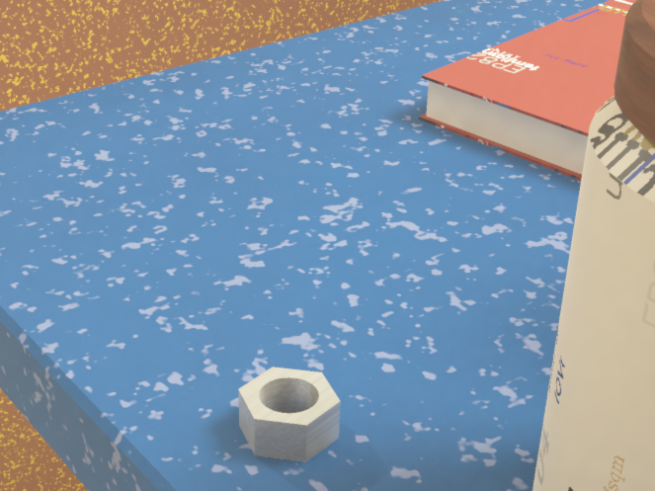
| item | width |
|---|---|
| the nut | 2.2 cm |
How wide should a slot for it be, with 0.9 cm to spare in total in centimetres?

It works out to 3.1 cm.

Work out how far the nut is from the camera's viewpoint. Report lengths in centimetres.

25.9 cm from the camera.

